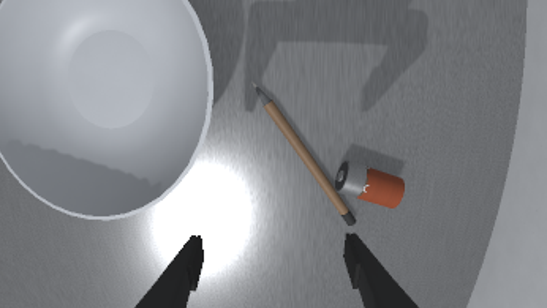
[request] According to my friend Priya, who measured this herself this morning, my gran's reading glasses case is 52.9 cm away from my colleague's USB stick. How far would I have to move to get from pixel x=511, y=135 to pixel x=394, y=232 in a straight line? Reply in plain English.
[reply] A string stretched from pixel x=511, y=135 to pixel x=394, y=232 would measure 14.5 cm.
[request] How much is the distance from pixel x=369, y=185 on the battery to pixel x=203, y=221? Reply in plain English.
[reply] The 3D distance between pixel x=369, y=185 on the battery and pixel x=203, y=221 comes to 14.1 cm.
